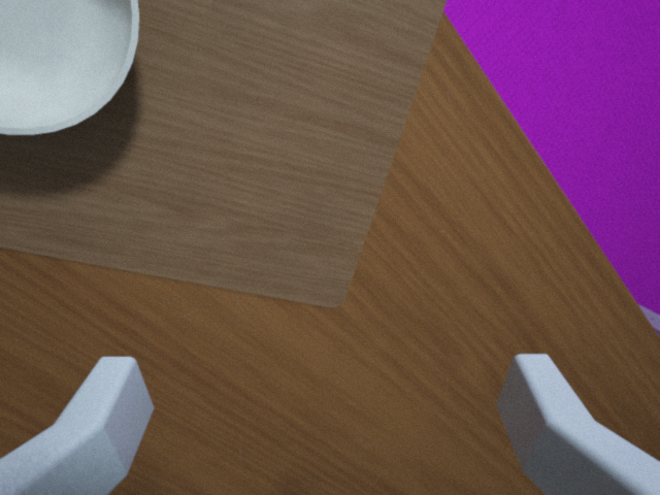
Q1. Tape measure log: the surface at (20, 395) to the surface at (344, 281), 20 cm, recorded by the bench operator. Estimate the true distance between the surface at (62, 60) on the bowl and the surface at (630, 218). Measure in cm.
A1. 127.2

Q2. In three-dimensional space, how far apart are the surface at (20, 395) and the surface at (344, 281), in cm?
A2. 20

